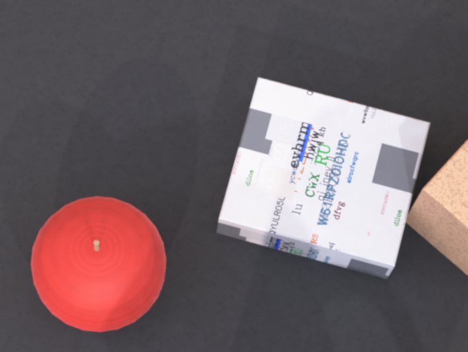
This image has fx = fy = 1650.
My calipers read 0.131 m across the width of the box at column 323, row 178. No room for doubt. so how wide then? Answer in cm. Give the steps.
True size ≈ 13.1 cm (your figure)
So the width is 13.1 cm.
